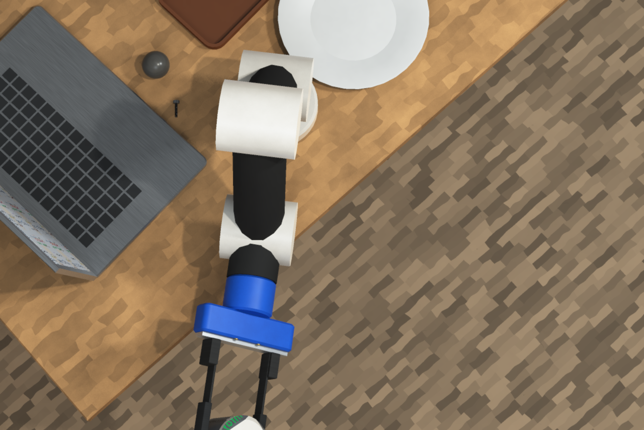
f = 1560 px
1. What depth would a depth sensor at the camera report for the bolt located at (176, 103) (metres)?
2.2
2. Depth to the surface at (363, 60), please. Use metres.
2.2
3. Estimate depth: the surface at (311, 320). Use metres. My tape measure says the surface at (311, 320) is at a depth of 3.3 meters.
3.3
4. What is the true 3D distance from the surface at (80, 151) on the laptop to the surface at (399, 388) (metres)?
1.1
